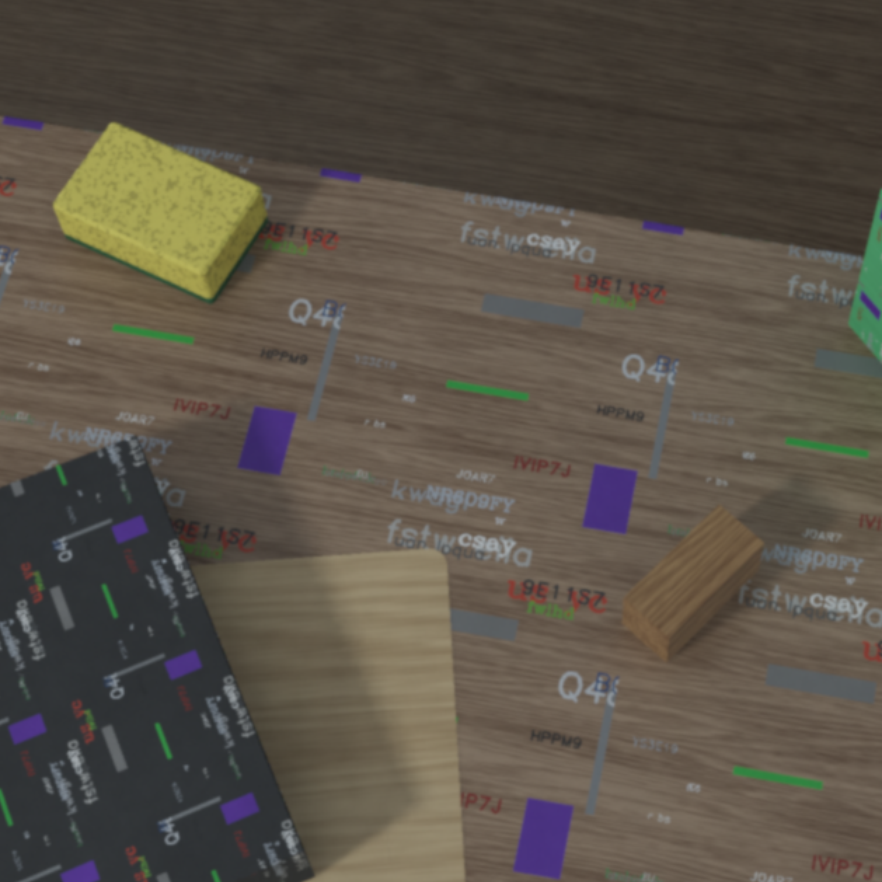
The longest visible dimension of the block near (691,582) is 8.7 cm.
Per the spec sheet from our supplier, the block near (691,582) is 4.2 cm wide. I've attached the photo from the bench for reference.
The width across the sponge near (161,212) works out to 7.7 cm.
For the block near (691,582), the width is 4.2 cm.
